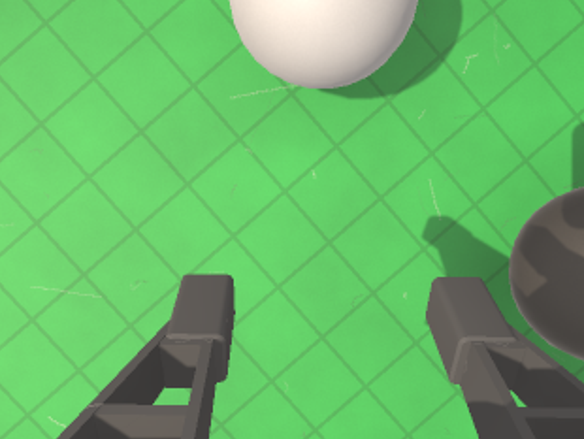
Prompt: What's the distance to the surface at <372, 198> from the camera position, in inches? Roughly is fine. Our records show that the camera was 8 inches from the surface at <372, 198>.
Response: 8 inches.

